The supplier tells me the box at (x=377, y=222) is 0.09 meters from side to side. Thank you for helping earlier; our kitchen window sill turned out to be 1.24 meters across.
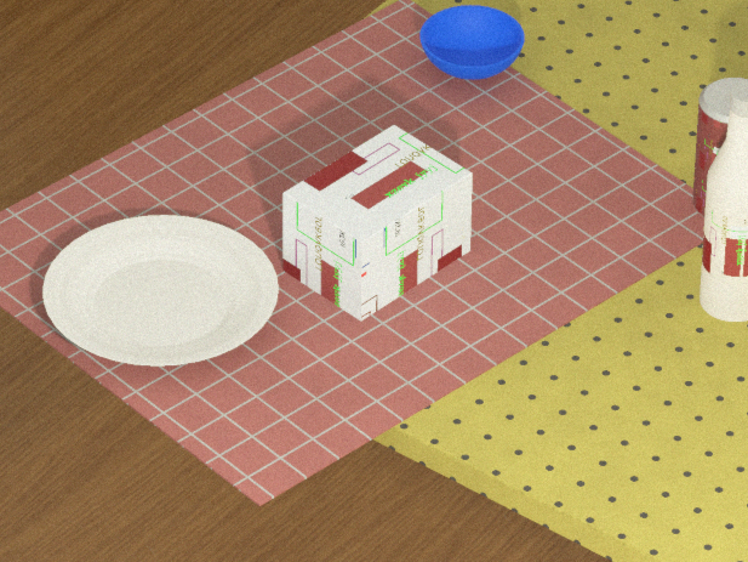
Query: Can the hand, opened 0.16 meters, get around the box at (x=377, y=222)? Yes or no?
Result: yes
